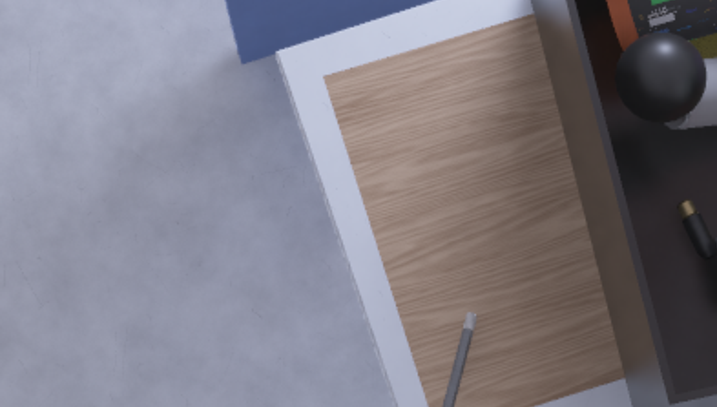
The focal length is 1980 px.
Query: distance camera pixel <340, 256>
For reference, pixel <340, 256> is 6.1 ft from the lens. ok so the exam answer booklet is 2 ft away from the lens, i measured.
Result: 6.1 ft.
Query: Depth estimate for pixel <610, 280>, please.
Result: 4 ft.
